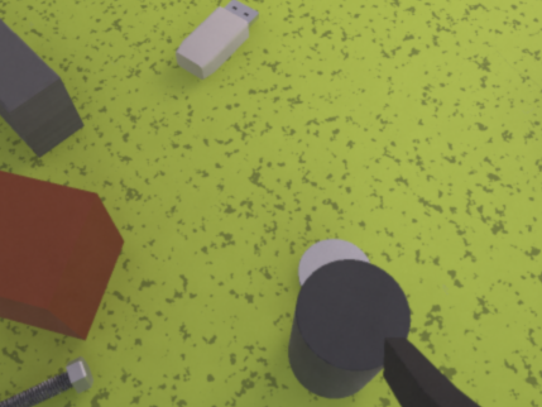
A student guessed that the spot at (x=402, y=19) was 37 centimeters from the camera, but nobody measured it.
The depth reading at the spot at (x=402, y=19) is 25 centimeters.
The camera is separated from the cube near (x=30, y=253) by 16 centimeters.
